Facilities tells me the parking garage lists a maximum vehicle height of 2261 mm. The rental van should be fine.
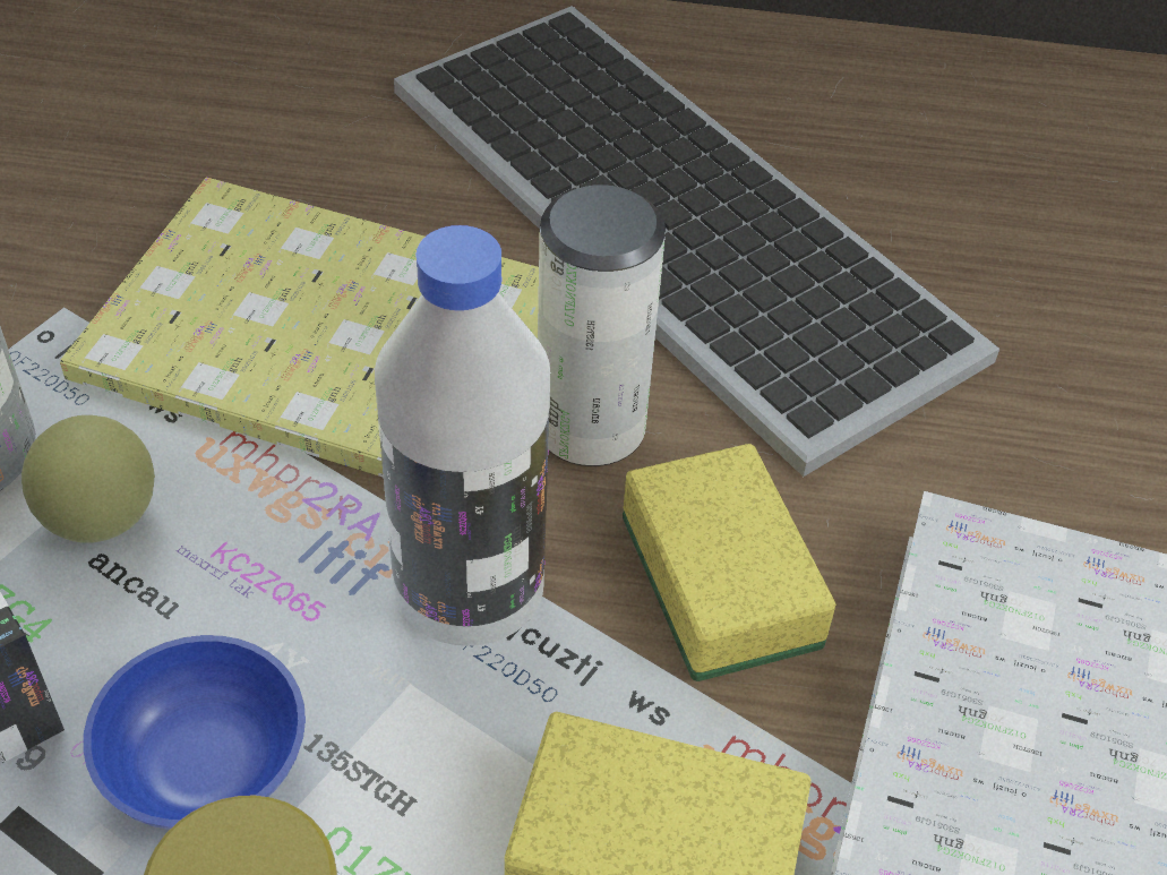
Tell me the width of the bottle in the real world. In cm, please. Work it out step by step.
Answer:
Depth ≈ 60.6 cm
Opposite edges: (379, 435), (548, 435)
Span in pixels = 548 - 379 = 169 px
Focal length ≈ 1590 px
Physical span = depth × span in pixels / focal length = 60.6 × 169 / 1590 = 6.4 cm
